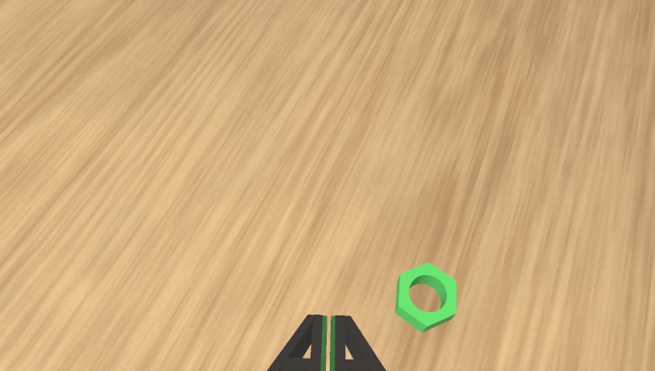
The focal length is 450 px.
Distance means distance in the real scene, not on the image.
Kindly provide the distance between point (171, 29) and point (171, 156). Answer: The vector from point (171, 29) to point (171, 156) has a length of 79 mm.
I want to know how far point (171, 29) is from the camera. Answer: The z-distance from the camera to point (171, 29) is 231 mm.
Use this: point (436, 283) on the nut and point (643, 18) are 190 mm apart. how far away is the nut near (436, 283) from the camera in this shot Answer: Seen from the camera, the nut near (436, 283) lies at a depth of 160 mm.
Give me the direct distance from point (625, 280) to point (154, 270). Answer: Between point (625, 280) and point (154, 270), the distance is 177 mm.
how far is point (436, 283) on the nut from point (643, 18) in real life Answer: From point (436, 283) on the nut to point (643, 18) it is 190 mm.
